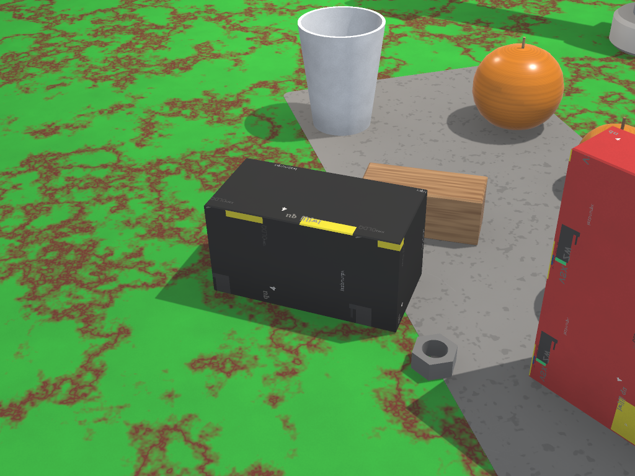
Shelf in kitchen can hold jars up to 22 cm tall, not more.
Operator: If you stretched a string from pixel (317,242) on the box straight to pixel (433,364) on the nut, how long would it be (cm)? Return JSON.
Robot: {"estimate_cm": 10.5}
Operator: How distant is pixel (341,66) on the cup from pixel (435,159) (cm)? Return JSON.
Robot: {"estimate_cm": 11.7}
